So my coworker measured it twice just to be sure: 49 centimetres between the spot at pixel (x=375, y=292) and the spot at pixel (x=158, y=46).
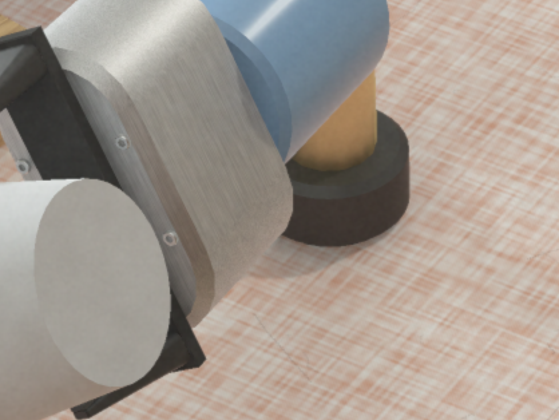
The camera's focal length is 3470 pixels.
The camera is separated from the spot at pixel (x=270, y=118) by 113.3 centimetres.
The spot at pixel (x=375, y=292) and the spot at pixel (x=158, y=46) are 49 centimetres apart.
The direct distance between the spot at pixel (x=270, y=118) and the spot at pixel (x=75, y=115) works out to 8.2 centimetres.
